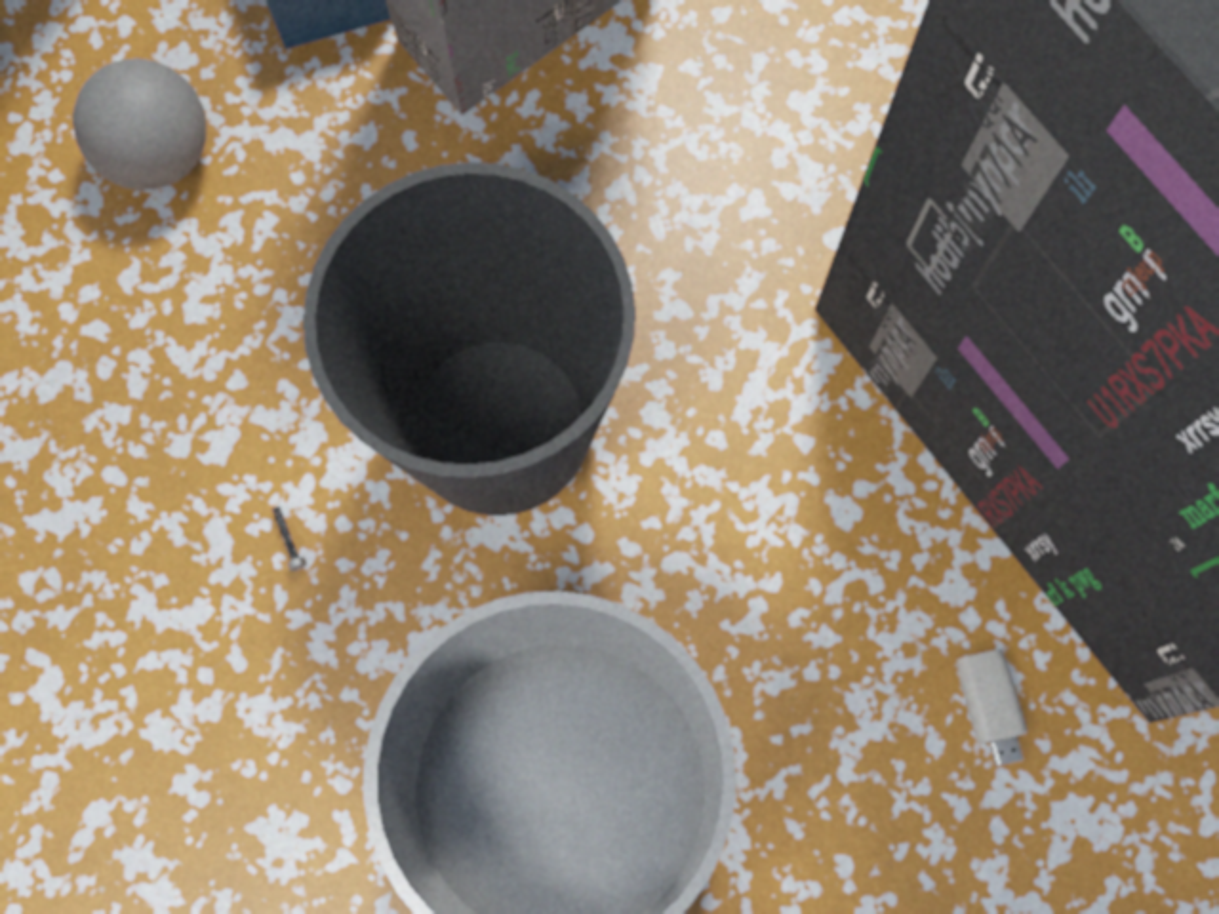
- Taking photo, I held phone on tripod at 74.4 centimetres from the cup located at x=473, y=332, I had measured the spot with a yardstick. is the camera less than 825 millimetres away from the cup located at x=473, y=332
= yes
